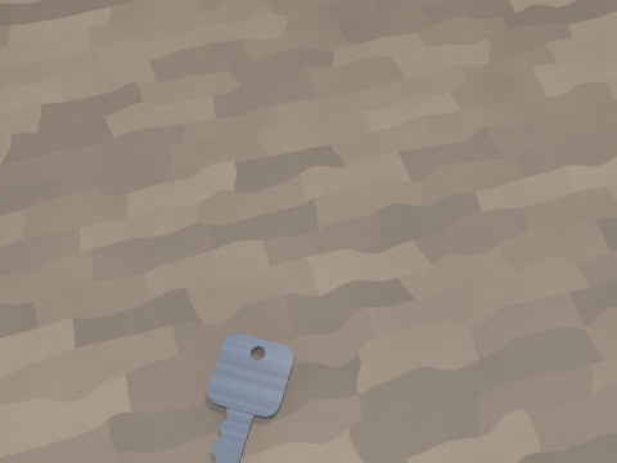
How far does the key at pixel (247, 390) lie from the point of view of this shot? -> approx. 7 inches
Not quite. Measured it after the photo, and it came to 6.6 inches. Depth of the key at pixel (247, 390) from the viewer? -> 6.6 inches
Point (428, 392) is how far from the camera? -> approx. 6.7 inches
